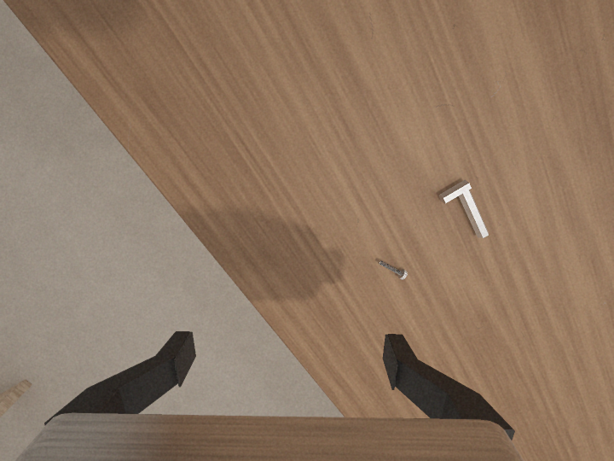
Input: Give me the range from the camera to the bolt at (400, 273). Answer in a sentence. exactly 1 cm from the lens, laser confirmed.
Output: I think there's been a mix-up: it looks like 20.2 cm, not 1 cm.
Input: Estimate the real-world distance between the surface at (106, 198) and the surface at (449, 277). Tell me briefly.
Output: About 110.4 cm, straight-line.
